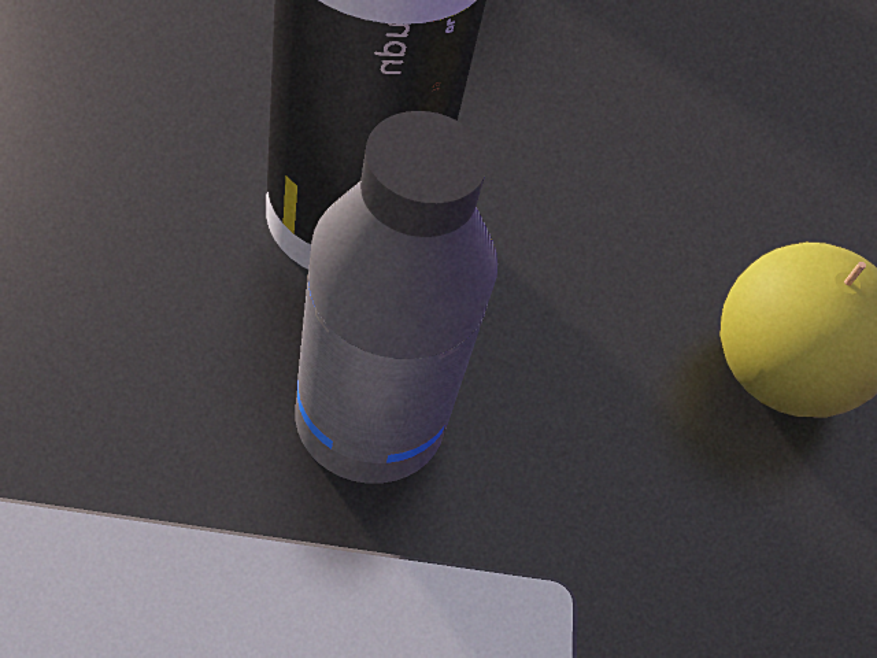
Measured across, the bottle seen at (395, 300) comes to 0.05m.
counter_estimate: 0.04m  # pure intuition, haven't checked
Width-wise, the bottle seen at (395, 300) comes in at 0.05m.
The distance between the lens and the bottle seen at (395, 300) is 0.28m.
